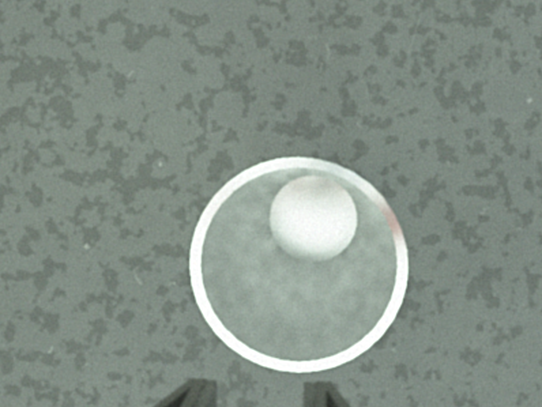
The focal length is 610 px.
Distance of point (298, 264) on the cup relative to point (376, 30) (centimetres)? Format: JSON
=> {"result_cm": 12.1}
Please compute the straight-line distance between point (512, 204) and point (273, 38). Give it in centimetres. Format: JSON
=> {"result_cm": 14.5}
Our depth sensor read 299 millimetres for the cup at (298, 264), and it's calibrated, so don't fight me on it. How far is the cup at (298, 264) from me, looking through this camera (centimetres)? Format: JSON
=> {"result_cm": 29.9}
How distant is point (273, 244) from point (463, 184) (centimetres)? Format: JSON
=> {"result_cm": 9.9}
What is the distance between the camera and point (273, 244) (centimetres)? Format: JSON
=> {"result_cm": 30}
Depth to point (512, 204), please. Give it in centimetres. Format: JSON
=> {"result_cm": 29.6}
